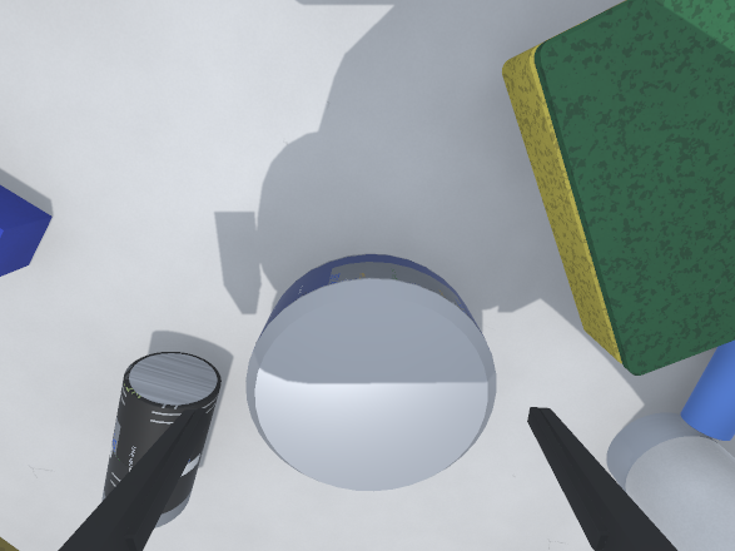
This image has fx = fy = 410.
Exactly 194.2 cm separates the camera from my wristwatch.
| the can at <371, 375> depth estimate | 13 cm |
